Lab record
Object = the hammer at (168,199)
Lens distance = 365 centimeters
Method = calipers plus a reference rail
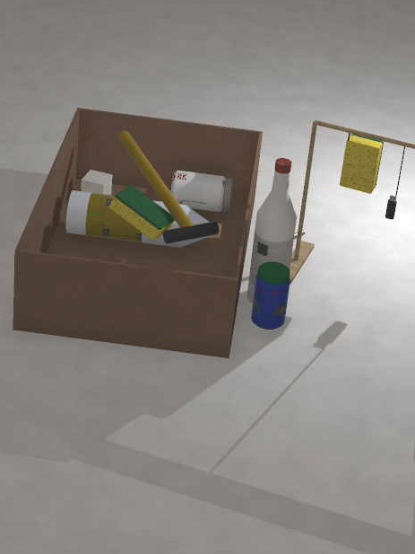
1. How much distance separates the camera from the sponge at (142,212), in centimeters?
358
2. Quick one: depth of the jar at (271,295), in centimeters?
340
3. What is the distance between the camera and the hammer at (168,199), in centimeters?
365
